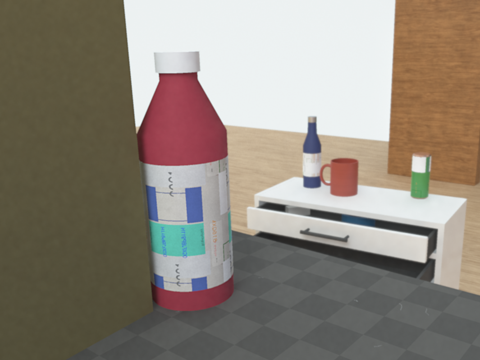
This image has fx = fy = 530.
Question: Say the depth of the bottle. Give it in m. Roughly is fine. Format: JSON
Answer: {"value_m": 0.34}

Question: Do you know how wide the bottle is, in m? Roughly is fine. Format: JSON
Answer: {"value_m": 0.06}

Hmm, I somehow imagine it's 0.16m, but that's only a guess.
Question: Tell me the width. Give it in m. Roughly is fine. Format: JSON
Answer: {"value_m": 0.06}

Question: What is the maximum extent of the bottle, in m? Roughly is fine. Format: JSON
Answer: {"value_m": 0.18}

